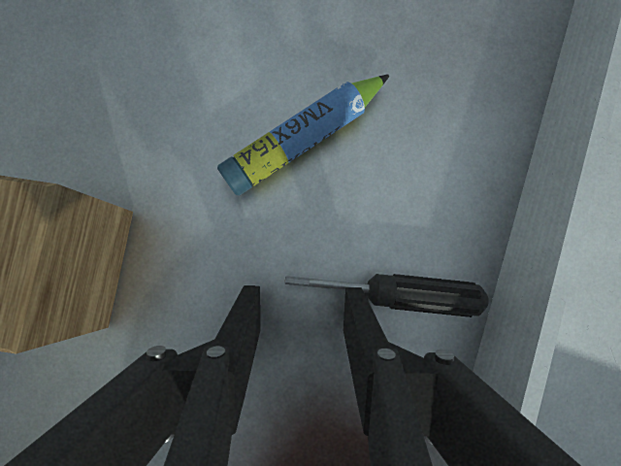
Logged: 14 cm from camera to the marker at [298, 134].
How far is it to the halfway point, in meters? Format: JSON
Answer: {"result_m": 0.07}
